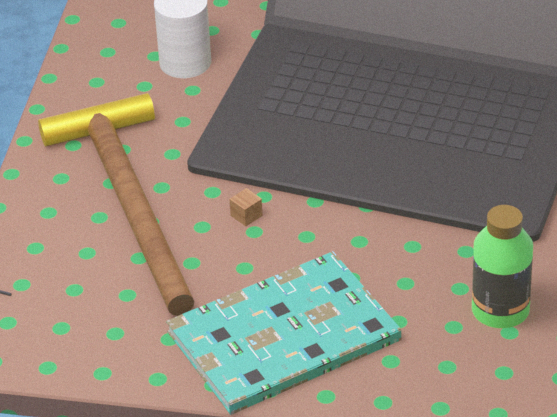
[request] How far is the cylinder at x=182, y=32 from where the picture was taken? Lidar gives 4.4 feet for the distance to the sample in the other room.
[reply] 7.3 feet.
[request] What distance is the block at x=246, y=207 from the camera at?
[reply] 6.8 feet.
